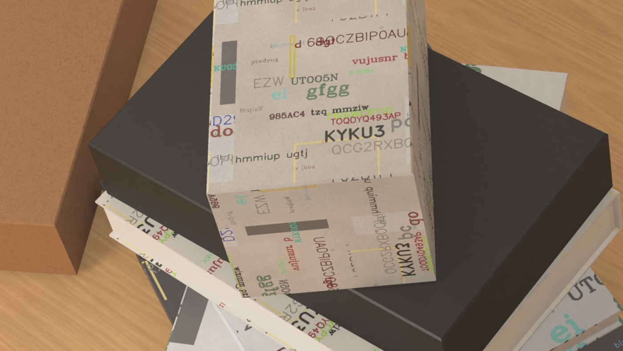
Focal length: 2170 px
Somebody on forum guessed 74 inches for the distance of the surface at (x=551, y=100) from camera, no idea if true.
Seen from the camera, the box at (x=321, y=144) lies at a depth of 30.2 inches.
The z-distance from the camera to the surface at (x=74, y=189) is 38.4 inches.
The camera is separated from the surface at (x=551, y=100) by 37 inches.
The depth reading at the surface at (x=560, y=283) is 33.9 inches.
